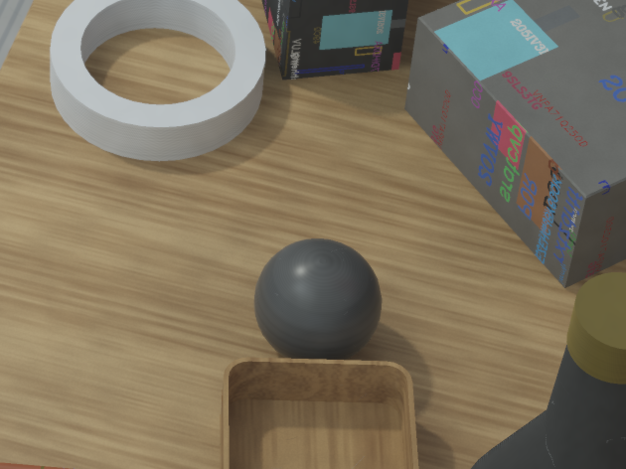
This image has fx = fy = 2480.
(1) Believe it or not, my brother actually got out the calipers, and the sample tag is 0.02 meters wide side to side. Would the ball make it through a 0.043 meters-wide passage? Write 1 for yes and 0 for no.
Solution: 0
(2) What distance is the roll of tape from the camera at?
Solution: 1.179 meters
